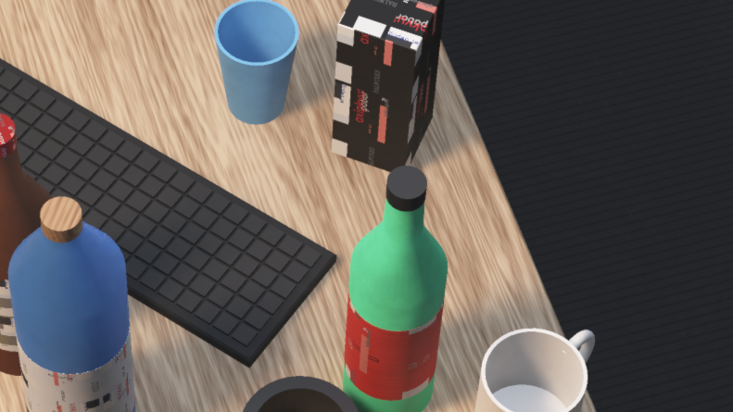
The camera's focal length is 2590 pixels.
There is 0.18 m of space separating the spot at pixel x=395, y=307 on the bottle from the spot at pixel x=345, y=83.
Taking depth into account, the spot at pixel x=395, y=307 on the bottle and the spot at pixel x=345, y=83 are 0.18 m apart.
